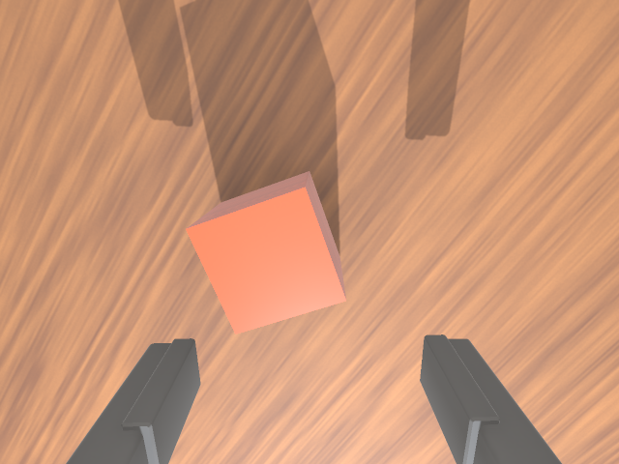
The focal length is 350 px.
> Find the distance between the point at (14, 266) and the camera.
0.15 m
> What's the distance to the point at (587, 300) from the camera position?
0.14 m
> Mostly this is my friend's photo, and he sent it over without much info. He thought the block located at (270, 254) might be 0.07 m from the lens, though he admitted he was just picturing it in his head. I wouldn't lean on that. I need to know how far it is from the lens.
0.1 m
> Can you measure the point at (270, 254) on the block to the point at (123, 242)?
0.08 m
